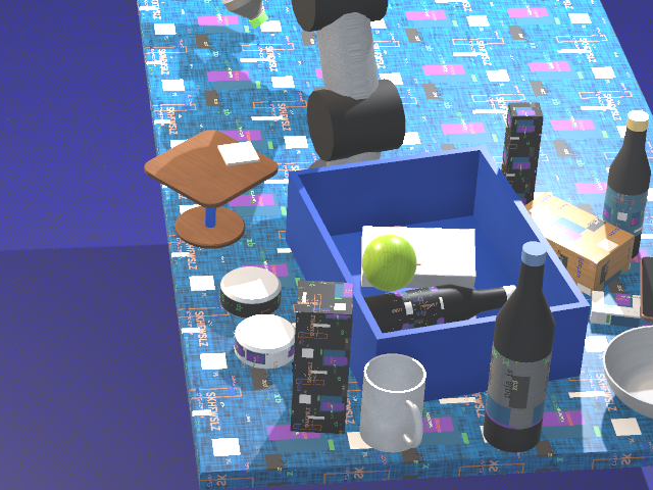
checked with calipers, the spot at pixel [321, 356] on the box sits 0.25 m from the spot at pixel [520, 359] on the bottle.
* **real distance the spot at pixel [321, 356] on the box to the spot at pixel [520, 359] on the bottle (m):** 0.25
